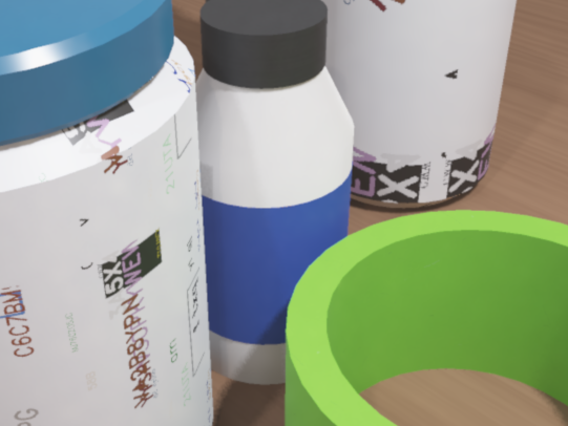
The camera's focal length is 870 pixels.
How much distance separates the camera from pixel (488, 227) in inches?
8.8
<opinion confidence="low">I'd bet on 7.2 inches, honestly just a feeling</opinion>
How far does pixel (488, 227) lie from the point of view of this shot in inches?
8.8
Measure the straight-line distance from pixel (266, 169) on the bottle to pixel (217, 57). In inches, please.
1.1
